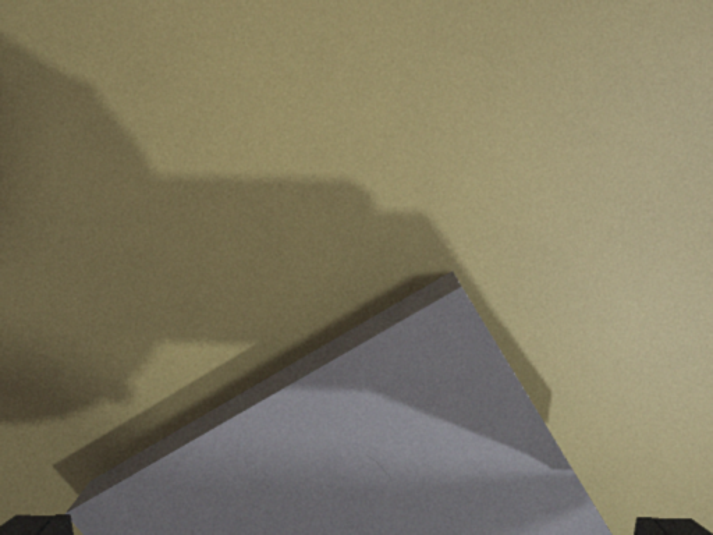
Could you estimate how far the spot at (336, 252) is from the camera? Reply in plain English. In camera coordinates, the spot at (336, 252) has a depth of 88 mm.
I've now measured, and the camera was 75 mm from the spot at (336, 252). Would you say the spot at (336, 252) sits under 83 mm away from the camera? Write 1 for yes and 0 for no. 1
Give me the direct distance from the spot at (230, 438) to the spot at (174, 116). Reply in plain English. Between the spot at (230, 438) and the spot at (174, 116), the distance is 45 mm.
